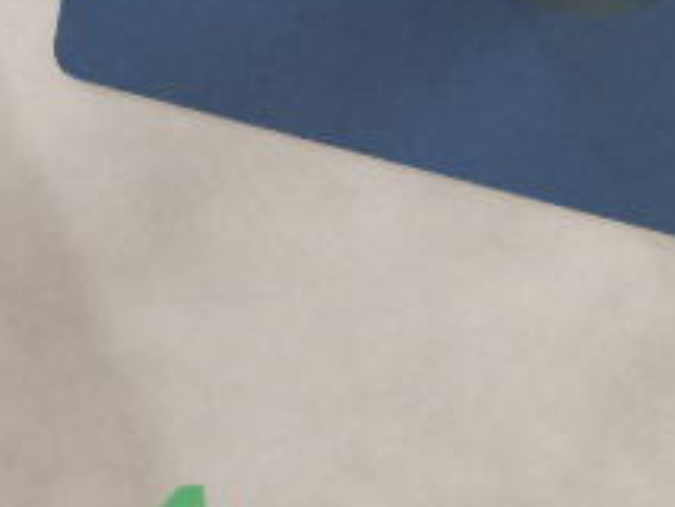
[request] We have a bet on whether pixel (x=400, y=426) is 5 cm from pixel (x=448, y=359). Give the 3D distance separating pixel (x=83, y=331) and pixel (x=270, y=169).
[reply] 9 cm
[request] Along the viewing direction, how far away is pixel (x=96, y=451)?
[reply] 41 cm
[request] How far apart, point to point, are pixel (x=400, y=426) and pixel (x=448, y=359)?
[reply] 3 cm
